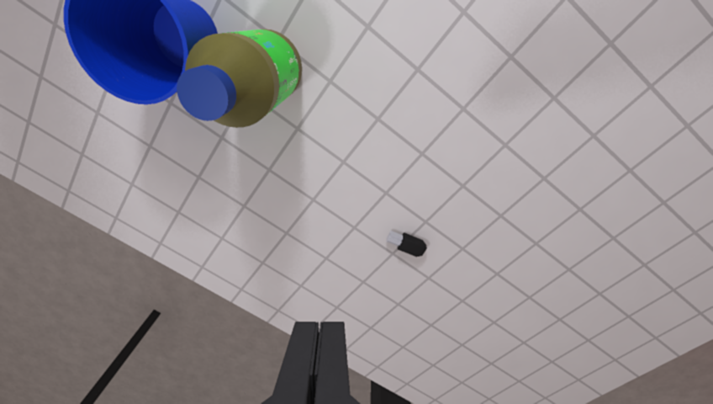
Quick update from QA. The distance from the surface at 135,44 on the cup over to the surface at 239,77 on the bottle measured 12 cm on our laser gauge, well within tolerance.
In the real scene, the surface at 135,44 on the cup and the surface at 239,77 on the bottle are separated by 12 cm, point to point.
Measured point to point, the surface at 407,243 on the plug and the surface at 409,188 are 5 cm apart.
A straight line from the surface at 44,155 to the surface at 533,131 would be 42 cm long.
